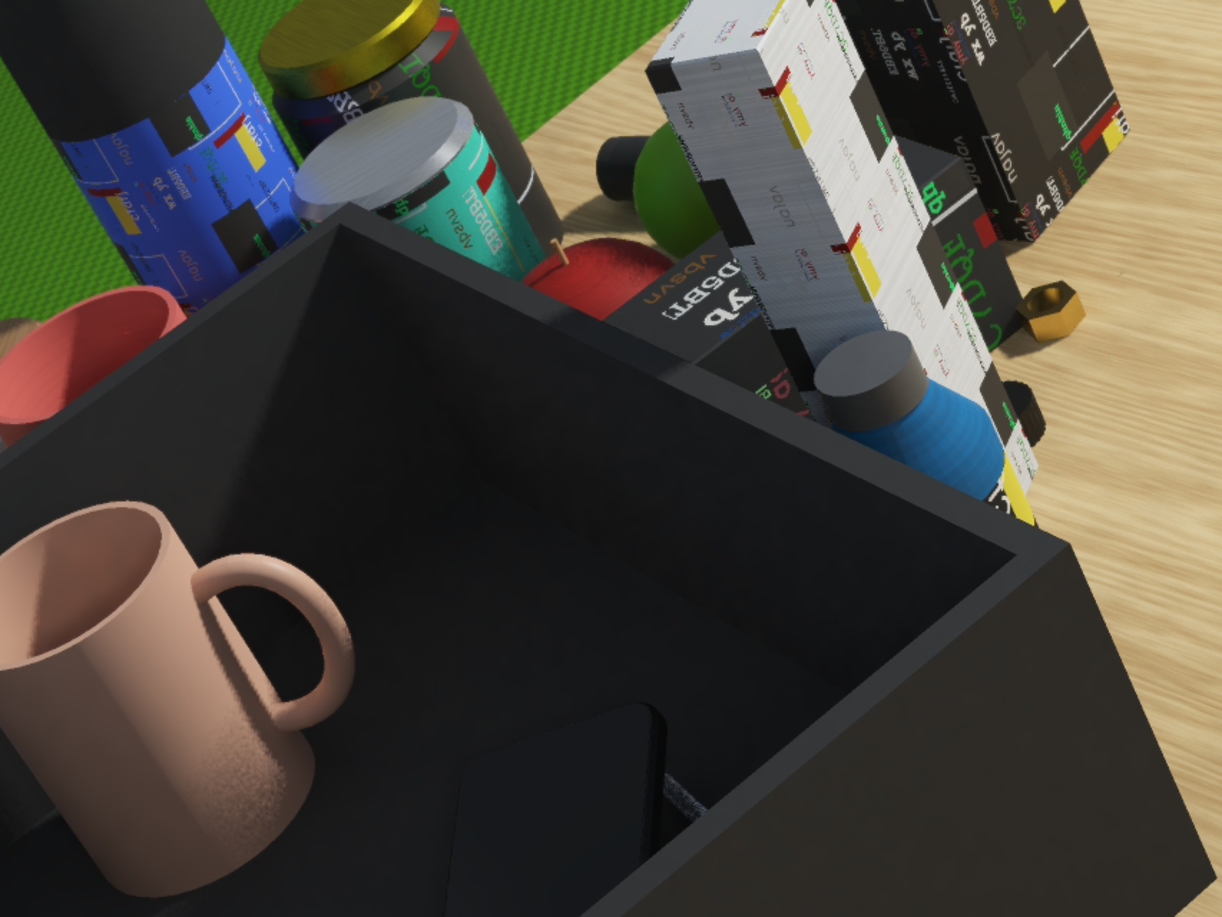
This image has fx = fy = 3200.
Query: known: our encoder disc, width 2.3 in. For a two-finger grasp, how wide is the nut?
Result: Close to 0.8 in.
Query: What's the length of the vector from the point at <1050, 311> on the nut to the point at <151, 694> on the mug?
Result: 12.9 in
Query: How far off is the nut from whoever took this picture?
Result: Looks like 42.8 in.
